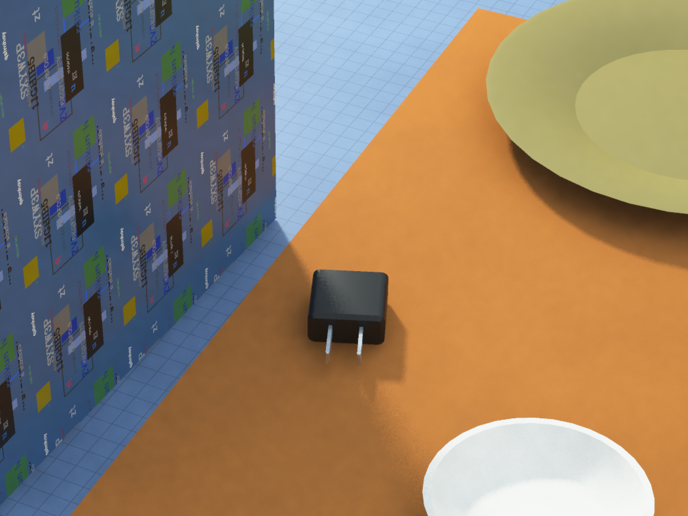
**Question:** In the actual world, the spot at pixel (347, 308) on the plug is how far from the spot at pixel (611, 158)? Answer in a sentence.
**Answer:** In the real scene, the spot at pixel (347, 308) on the plug and the spot at pixel (611, 158) are separated by 17.5 cm, point to point.

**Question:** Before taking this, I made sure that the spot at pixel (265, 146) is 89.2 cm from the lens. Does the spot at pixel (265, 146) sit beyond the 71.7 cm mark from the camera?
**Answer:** Yes.

